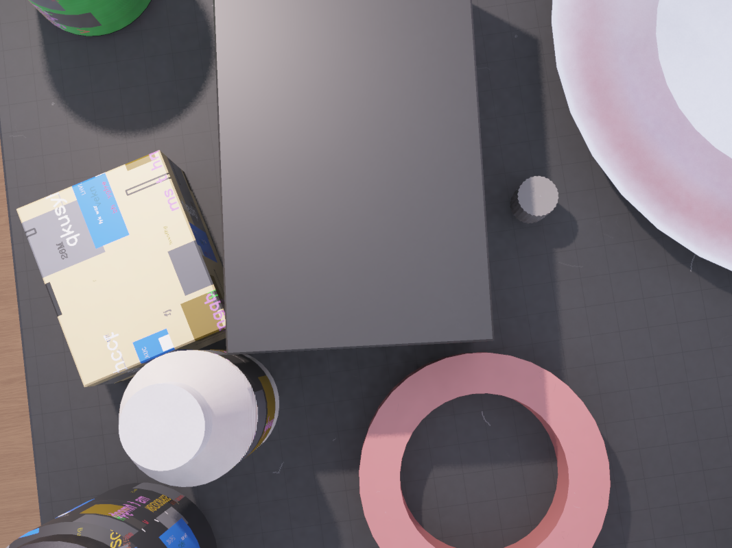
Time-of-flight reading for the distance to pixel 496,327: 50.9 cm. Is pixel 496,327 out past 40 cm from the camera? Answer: Yes.
